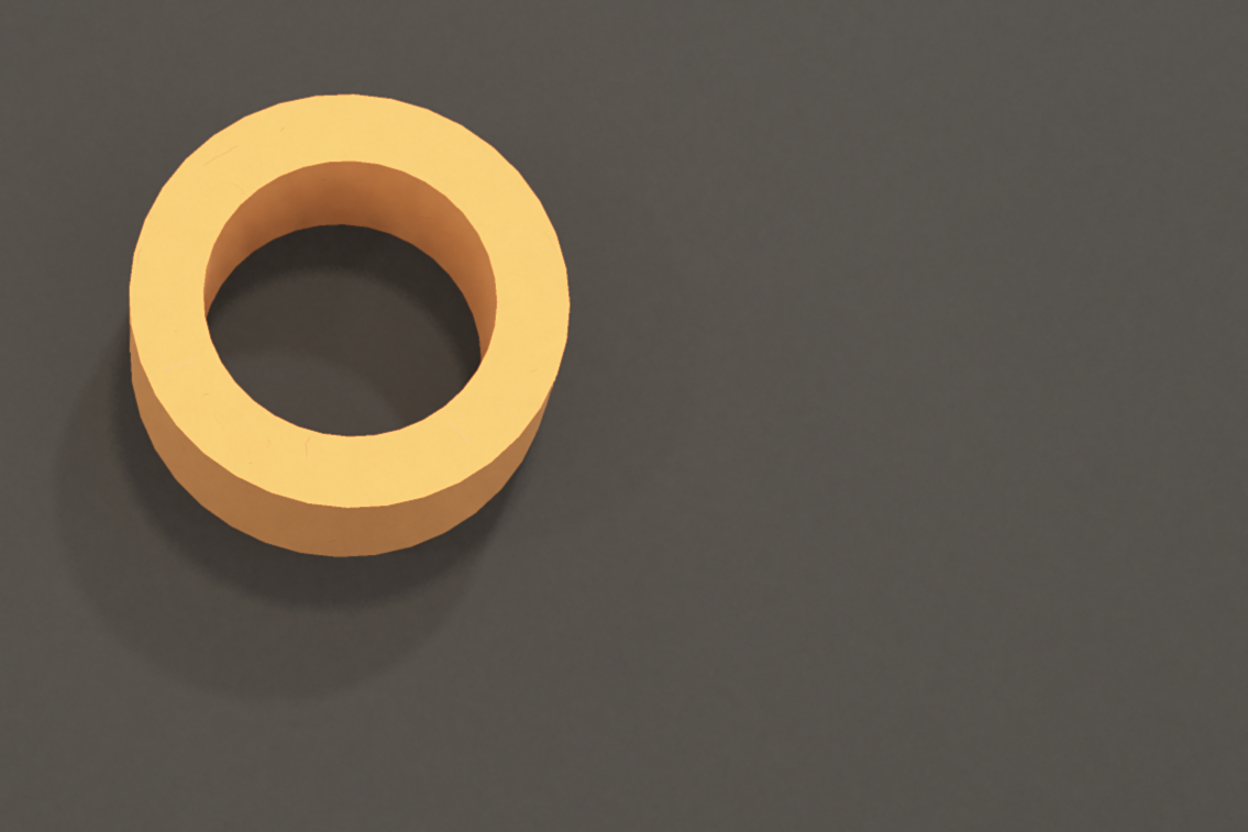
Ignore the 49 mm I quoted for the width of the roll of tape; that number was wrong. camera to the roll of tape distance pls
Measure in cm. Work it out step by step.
Physical size ~ 4.7 cm
Edges: (133, 265), (552, 384)
Apparent size = sqrt((552 - 133)**2 + (384 - 265)**2) = 436 px
Focal length ~ 3460 px
Distance from the camera = focal length * physical size / apparent size = 3460 * 4.7 / 436 = 37.3 cm
